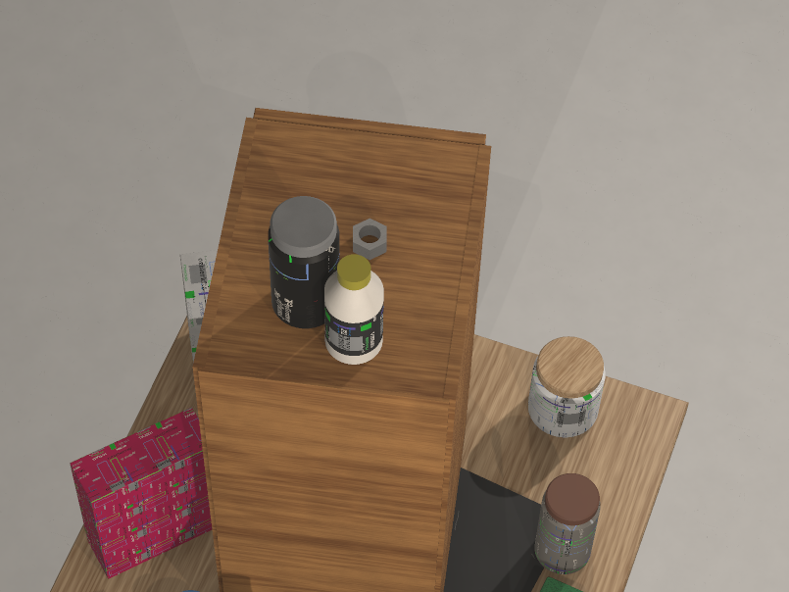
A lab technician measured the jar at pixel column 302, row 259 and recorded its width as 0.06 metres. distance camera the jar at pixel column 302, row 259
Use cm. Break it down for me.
Physical size = 6.0 cm (from the question)
Endpoints: (270, 264), (339, 260)
Size in the image = sqrt((339 - 270)^2 + (264 - 260)^2) = 69 px
Focal length ≈ 2170 px
Distance from the camera = focal length * physical size / size in the image = 2170 * 6.0 / 69 = 188.7 cm
